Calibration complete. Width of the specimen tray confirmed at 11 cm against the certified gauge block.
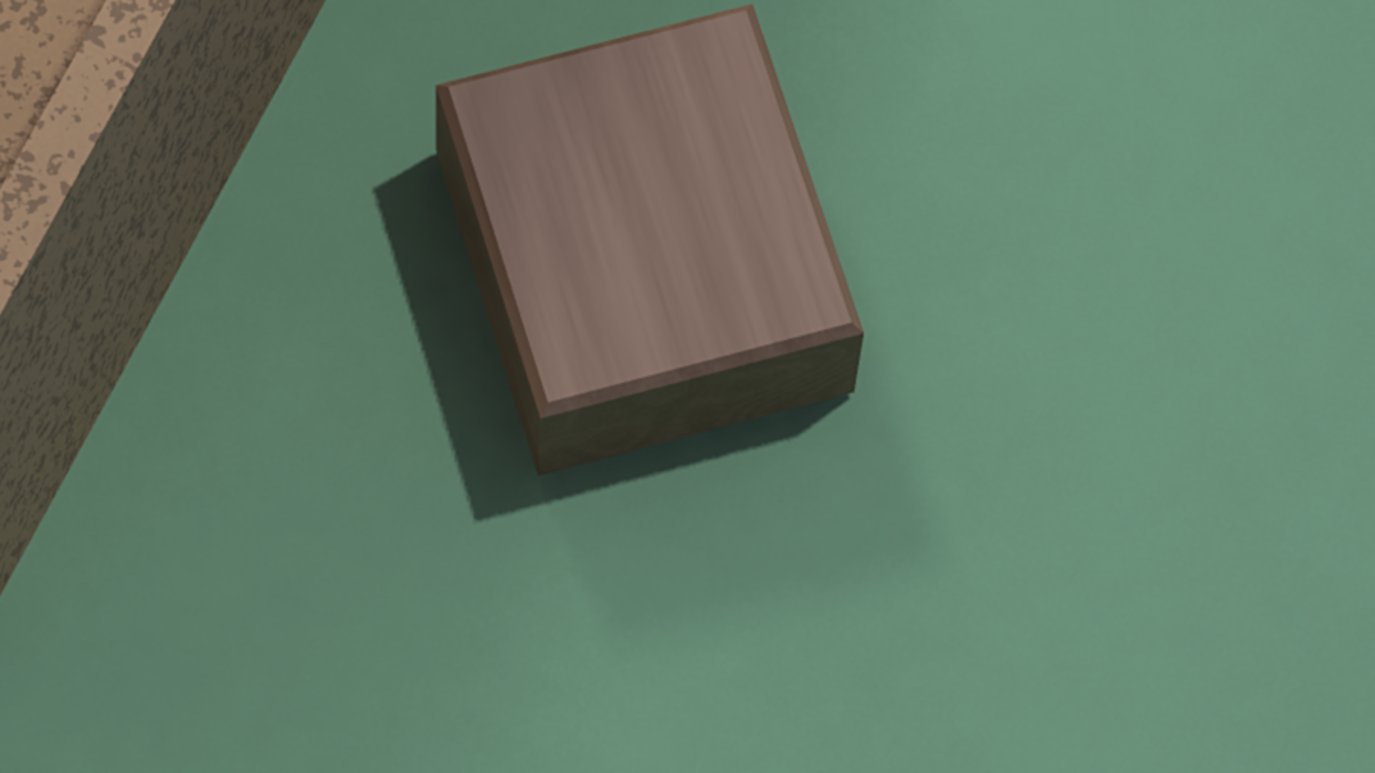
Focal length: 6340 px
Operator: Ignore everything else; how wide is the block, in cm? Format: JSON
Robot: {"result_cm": 4.7}
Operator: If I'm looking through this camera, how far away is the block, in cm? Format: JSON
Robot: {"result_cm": 84.1}
